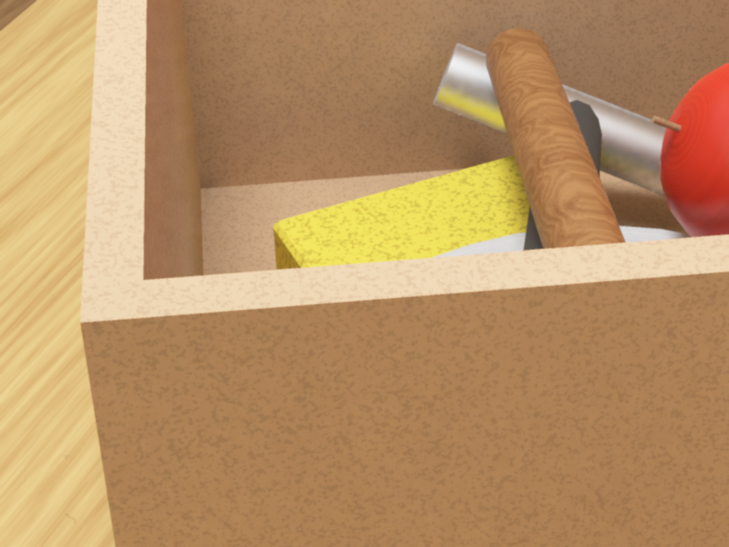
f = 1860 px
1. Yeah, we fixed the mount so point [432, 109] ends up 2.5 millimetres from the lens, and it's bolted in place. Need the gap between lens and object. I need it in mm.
That 2.5 millimetres doesn't fit this picture. I'd estimate 789 millimetres.
